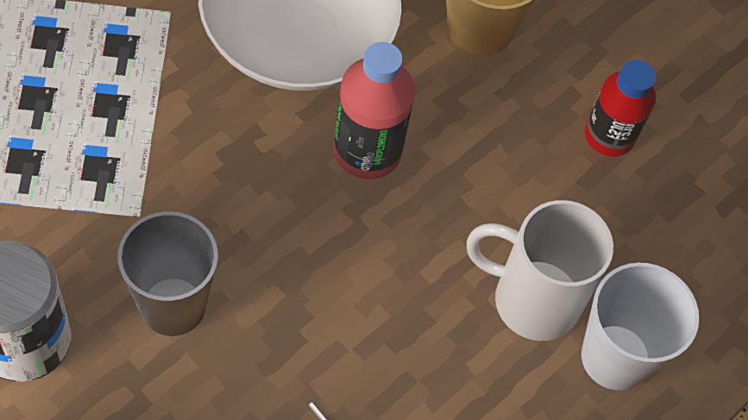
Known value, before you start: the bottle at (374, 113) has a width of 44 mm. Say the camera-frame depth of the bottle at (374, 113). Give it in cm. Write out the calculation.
Physical size = 4.4 cm (your figure)
Edges: (338, 105), (410, 115)
Apparent size = sqrt((410 - 338)^2 + (115 - 105)^2) = 73 px
Focal length ≈ 1400 px
Depth = focal length * physical size / apparent size = 1400 * 4.4 / 73 = 84.4 cm
